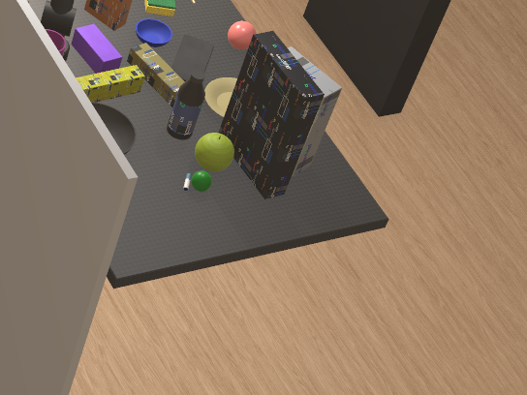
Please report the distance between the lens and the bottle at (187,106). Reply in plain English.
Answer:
The bottle at (187,106) has a depth from the camera of 3.73 m.
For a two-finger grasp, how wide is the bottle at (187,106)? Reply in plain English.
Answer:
The width across the bottle at (187,106) works out to 0.05 m.
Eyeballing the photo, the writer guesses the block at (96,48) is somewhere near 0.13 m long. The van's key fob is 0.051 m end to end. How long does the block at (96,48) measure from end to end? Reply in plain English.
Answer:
The overall length of the block at (96,48) works out to 0.12 m.
